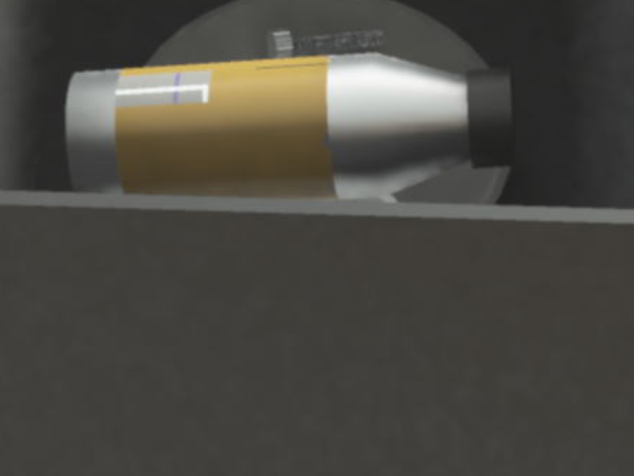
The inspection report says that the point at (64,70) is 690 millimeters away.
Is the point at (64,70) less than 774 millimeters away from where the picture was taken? Yes
